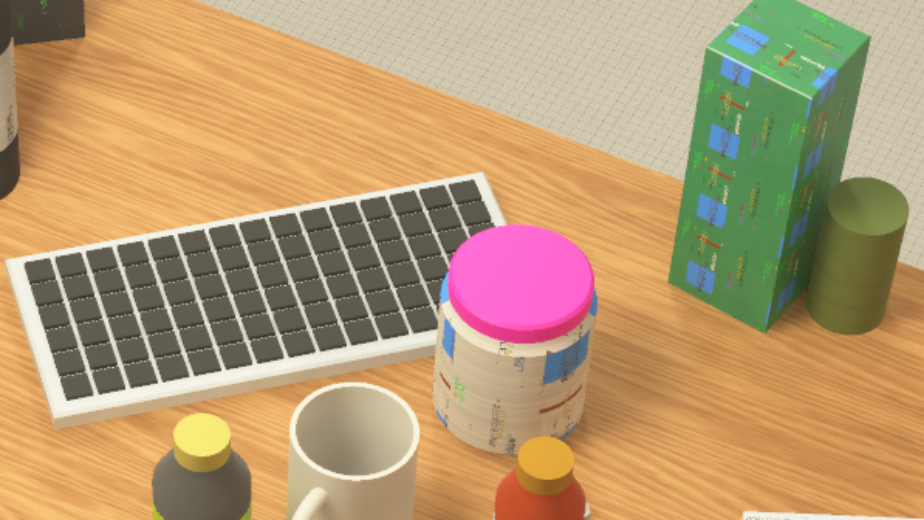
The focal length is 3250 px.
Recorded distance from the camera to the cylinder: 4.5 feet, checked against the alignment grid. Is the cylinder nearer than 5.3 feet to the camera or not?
yep
